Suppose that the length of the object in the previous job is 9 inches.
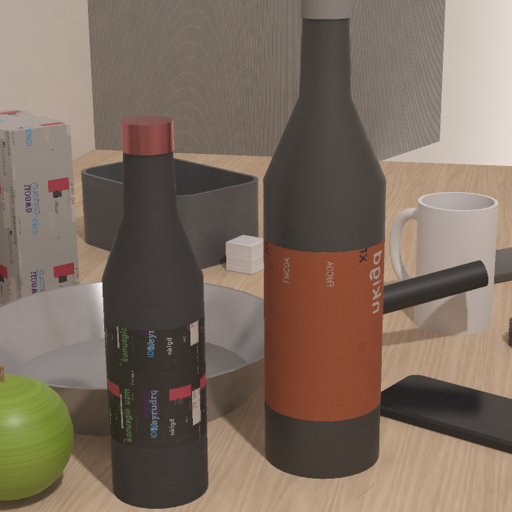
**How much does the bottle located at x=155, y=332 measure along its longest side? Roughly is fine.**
9 inches

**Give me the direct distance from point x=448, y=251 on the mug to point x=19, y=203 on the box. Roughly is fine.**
15 inches

